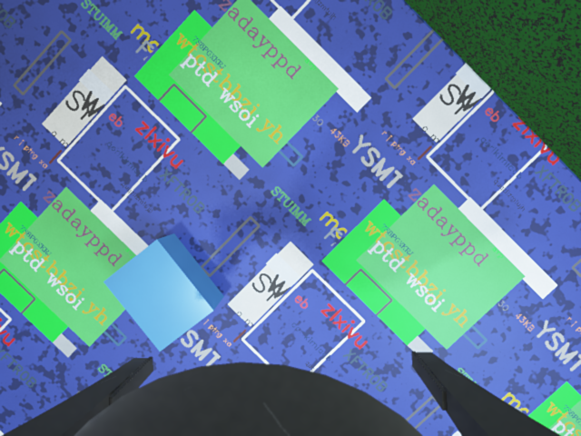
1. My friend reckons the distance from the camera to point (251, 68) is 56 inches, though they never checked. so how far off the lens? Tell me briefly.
Approximately 8.6 inches.
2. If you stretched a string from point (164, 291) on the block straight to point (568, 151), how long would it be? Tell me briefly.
About 32.1 inches.
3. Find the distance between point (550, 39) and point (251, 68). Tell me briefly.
Somewhere around 21.8 inches.
